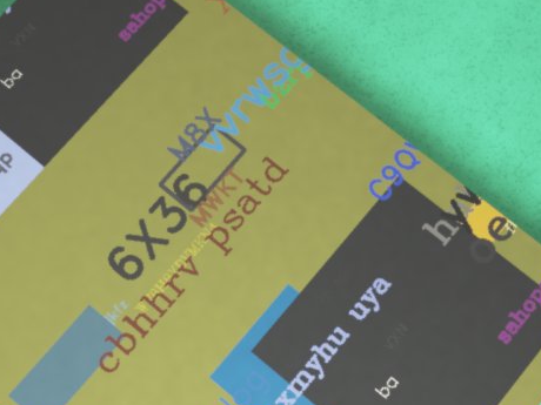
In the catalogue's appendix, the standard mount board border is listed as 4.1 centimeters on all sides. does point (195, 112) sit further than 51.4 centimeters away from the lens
No

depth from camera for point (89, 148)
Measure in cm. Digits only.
37

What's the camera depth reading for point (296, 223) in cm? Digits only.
36.2

